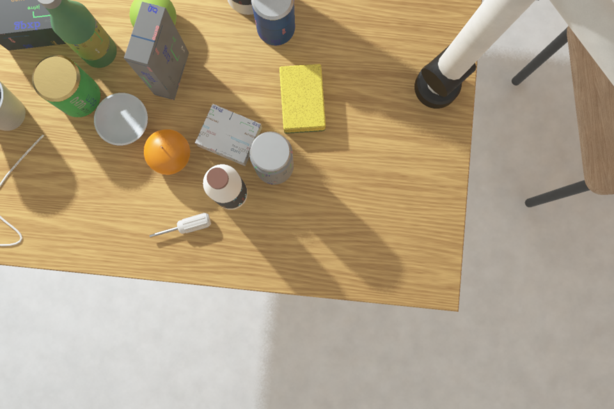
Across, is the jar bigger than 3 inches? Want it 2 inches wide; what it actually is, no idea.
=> No
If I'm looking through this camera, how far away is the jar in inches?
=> Approximately 37.8 inches
